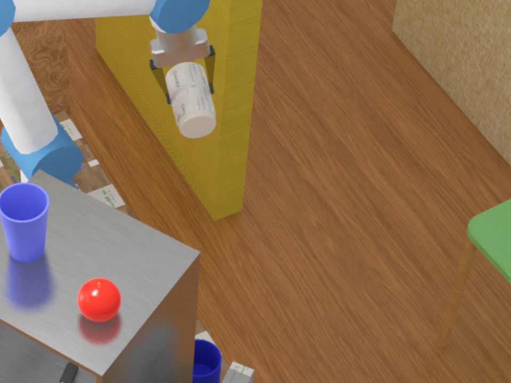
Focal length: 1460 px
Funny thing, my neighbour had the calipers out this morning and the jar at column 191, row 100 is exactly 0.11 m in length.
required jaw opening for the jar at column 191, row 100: 0.06 m
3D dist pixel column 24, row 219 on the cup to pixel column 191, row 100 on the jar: 0.51 m
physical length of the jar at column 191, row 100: 0.11 m
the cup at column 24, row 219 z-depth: 1.6 m
